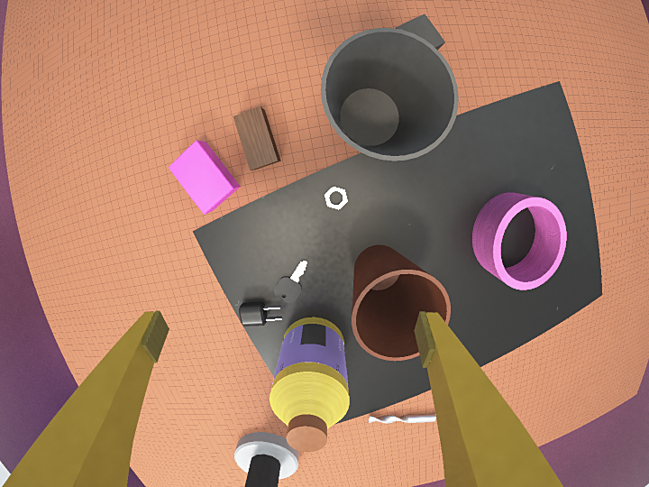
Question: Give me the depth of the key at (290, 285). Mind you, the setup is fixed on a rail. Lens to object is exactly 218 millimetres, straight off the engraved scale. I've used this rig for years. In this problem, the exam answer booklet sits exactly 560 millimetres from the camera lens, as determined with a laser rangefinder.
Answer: 218 millimetres

